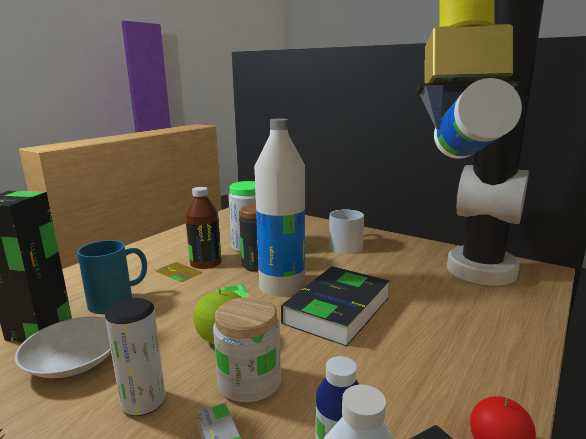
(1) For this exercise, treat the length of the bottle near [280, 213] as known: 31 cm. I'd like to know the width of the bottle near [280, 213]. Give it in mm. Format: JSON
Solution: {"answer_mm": 84}
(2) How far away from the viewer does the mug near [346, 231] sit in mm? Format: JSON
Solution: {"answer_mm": 937}
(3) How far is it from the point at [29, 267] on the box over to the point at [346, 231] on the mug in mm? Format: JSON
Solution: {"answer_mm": 588}
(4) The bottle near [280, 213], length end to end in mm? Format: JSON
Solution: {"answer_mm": 310}
